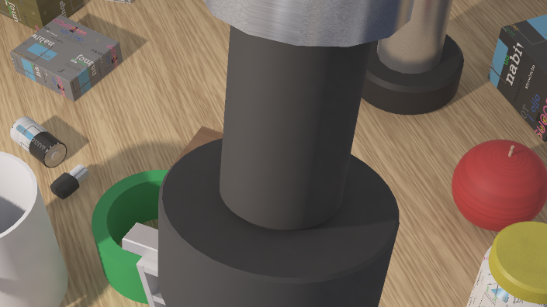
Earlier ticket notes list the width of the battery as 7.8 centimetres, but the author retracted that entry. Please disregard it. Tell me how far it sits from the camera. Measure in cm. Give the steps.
Physical span ~ 2.4 cm
Endpoints: (29, 152), (46, 131)
Span in pixels = sqrt((46 - 29)**2 + (152 - 131)**2) = 27 px
Focal length ~ 800 px
Depth = focal length * physical span / span in pixels = 800 * 2.4 / 27 = 71.1 cm
